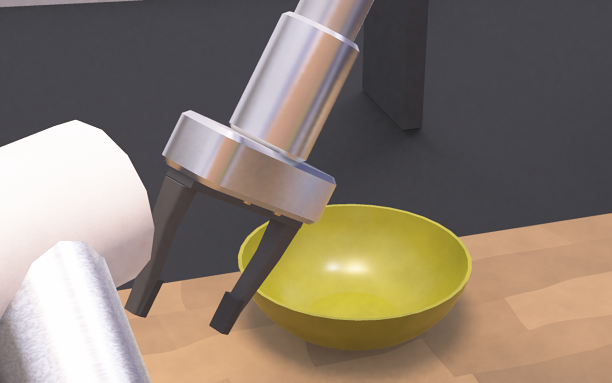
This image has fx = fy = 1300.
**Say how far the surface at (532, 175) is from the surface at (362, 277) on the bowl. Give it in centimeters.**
I'd say 205.5 centimetres.

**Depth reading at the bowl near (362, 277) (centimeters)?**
The depth is 112.8 centimetres.

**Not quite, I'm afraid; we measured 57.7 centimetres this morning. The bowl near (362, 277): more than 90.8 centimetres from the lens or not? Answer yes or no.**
no

